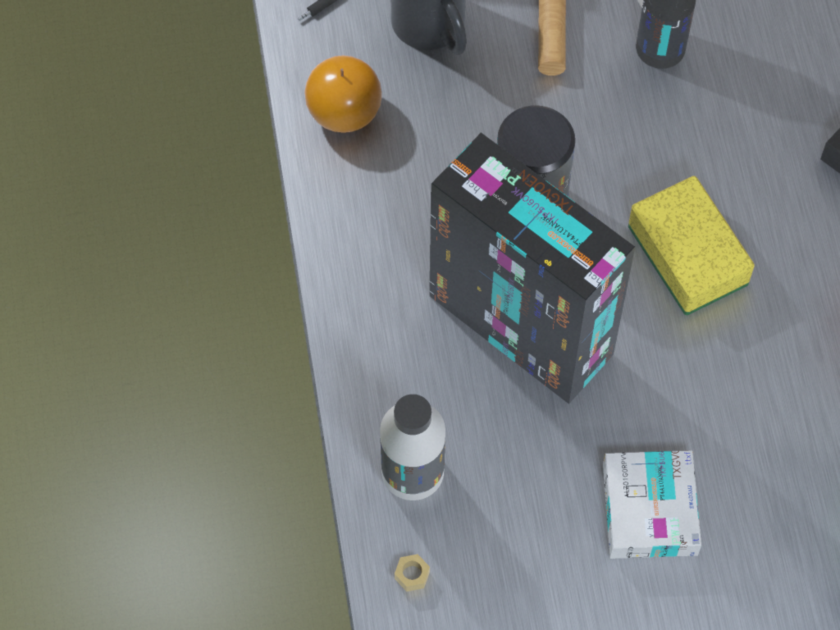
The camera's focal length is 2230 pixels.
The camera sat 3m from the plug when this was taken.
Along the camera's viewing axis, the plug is 3m out.
